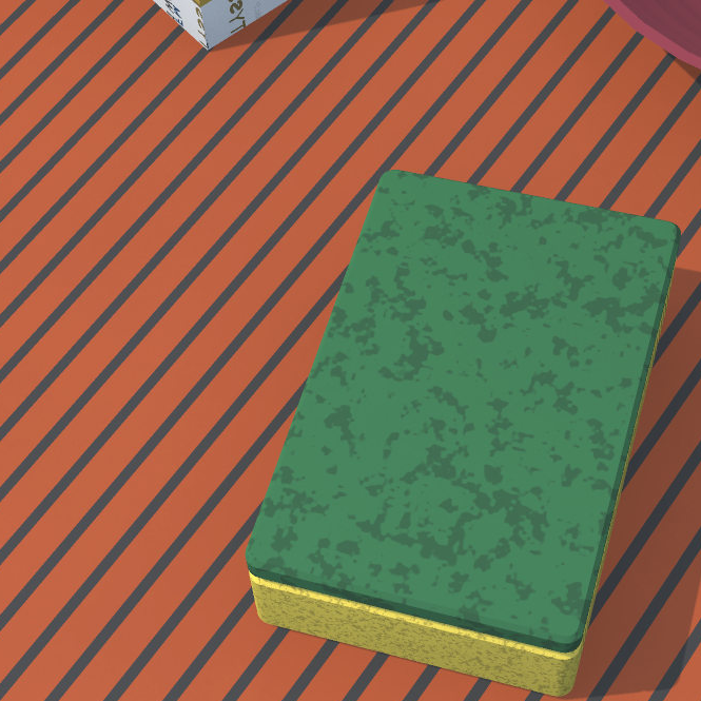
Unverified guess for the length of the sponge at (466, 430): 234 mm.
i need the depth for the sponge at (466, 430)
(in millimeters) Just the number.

320

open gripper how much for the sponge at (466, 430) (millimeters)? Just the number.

64

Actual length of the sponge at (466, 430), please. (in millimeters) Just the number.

100

